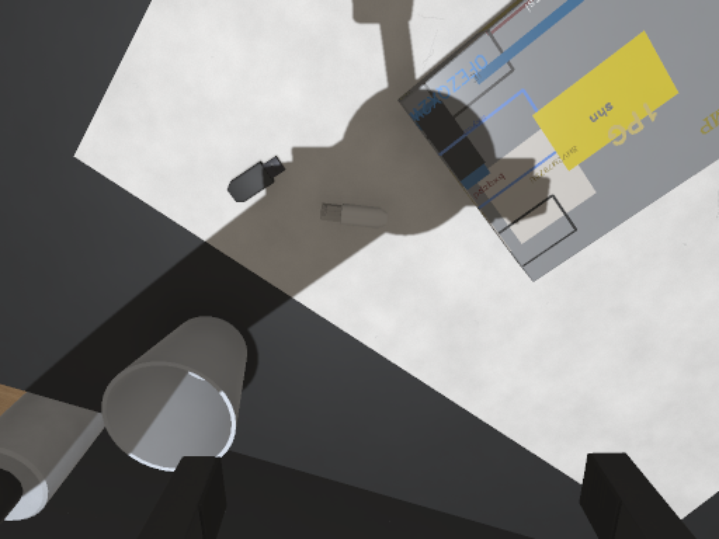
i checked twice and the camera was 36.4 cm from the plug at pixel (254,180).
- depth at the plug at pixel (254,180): 36.4 cm.
